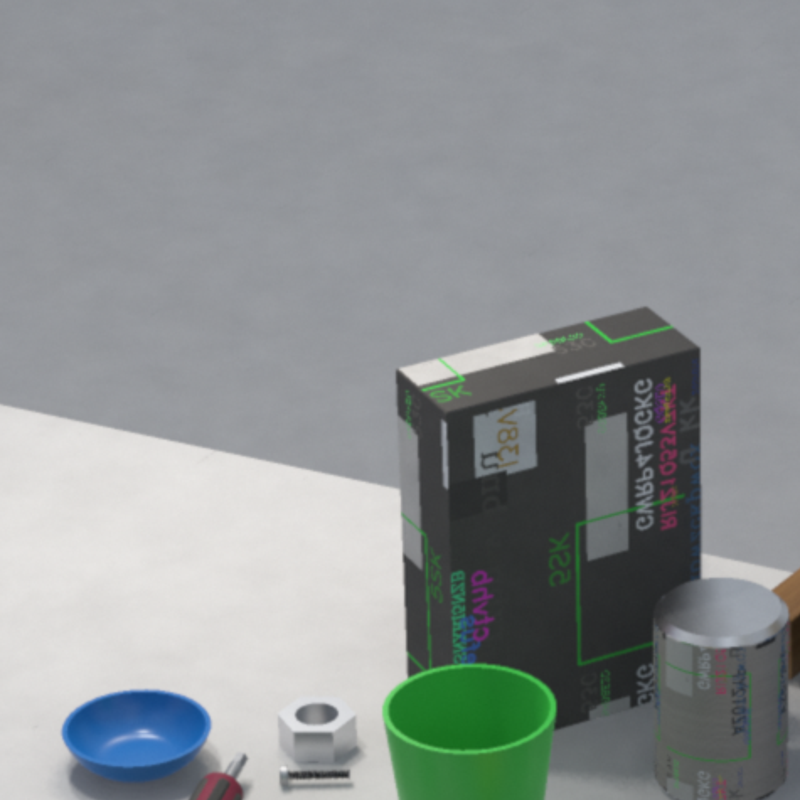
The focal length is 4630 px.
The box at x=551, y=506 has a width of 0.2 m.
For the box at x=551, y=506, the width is 0.2 m.
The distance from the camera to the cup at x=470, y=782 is 2.84 m.
